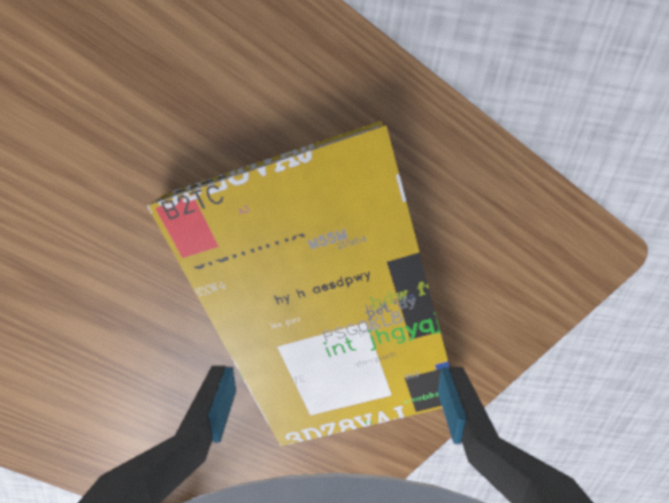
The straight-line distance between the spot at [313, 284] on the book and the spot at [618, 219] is 18.2 centimetres.
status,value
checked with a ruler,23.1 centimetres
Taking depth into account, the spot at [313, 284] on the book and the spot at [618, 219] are 23.1 centimetres apart.
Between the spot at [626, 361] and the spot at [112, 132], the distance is 45.3 centimetres.
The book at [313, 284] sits 28.2 centimetres from the camera.
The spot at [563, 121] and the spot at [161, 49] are 26.3 centimetres apart.
